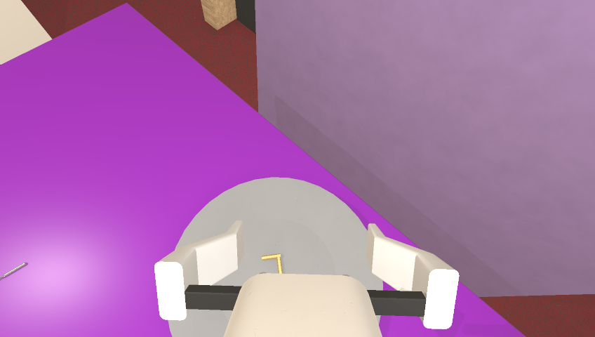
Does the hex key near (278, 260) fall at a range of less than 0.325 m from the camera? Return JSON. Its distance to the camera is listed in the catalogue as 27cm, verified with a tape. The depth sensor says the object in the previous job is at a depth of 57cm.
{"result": true}
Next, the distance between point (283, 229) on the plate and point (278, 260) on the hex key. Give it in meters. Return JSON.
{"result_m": 0.03}
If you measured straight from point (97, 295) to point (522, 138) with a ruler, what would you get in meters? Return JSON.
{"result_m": 0.534}
